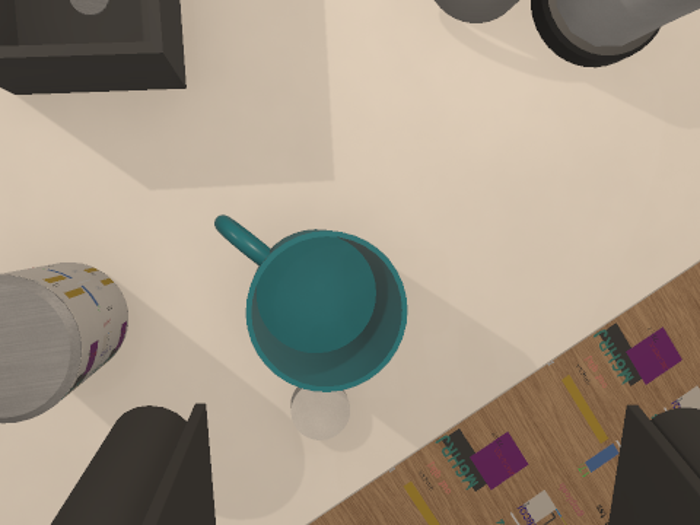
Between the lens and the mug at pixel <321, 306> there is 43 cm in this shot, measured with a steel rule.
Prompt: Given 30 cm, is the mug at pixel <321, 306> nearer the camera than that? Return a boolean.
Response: false

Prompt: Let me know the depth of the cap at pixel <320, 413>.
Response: Depth: 42 cm.

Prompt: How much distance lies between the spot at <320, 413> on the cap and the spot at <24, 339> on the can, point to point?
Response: It comes to 19 cm.

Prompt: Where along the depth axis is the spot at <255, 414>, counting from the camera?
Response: That's 43 cm.

